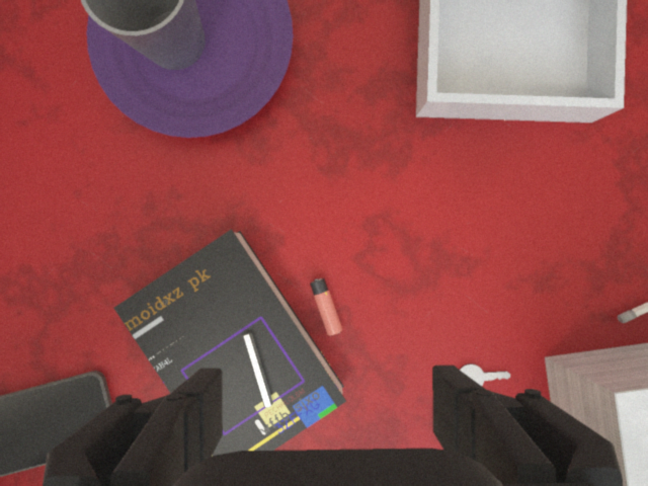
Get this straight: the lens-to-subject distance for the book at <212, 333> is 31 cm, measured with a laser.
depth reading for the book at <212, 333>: 31 cm
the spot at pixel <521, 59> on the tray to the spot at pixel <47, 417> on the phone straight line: 50.4 cm
